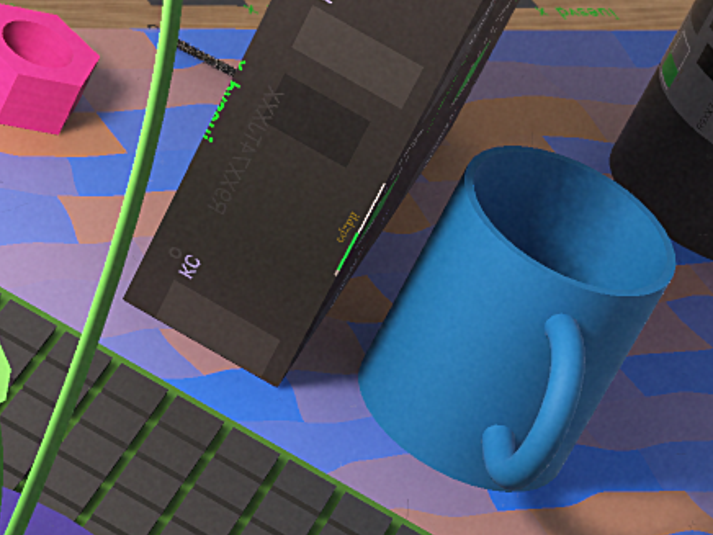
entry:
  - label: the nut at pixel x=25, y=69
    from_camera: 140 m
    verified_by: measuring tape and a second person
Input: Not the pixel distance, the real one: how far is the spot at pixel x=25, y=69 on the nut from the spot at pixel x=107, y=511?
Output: 21 centimeters
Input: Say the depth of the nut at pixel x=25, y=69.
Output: 140 m can't be right. It looks like about 139 centimeters.
